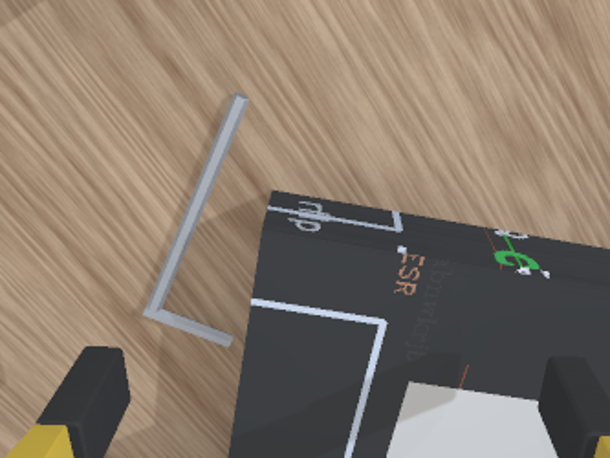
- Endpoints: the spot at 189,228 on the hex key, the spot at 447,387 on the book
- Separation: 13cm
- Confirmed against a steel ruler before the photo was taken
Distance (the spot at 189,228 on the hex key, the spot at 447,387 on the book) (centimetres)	13
